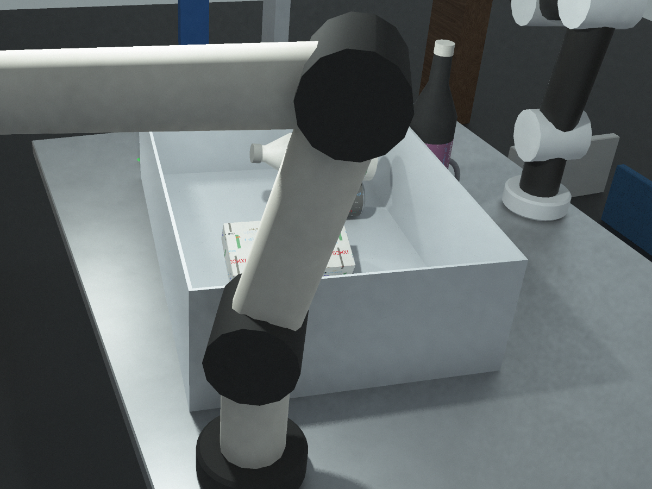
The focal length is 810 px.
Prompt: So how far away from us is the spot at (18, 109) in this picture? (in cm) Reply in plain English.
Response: 65 centimeters.

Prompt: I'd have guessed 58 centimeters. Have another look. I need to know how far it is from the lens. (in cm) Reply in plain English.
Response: Somewhere near 65 centimeters.

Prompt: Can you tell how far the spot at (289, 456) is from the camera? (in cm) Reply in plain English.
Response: I'd say 85 centimeters.

